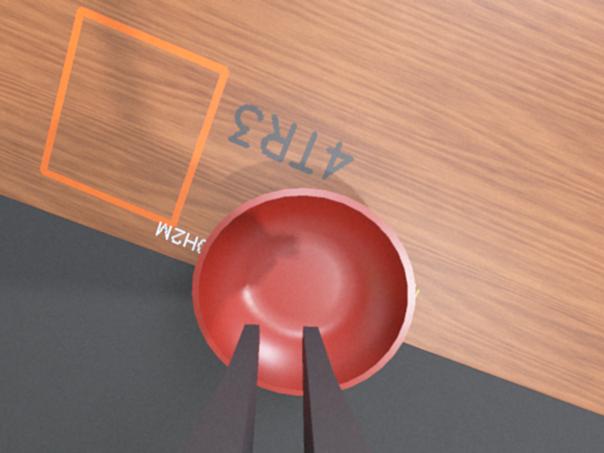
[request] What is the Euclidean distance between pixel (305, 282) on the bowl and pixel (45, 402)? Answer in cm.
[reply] 17.8 centimetres.
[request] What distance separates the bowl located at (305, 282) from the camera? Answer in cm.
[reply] 18.1 centimetres.
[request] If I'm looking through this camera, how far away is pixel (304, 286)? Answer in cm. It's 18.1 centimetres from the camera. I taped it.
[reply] 18.1 centimetres.
